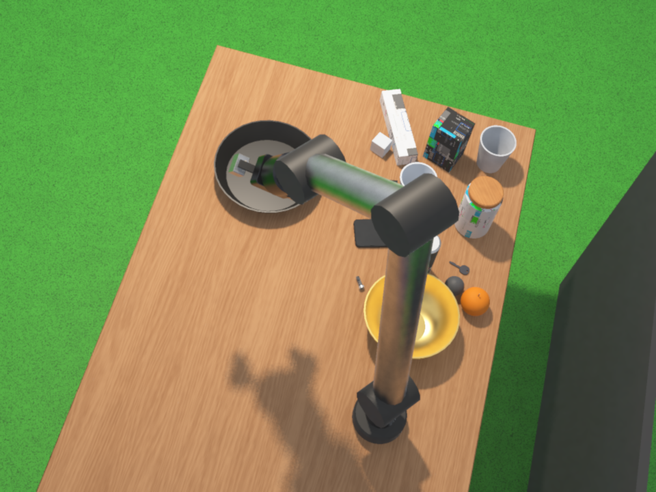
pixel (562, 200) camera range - 3.03 m
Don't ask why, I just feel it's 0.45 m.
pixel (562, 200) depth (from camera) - 3.03 m
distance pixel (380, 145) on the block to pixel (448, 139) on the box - 0.16 m
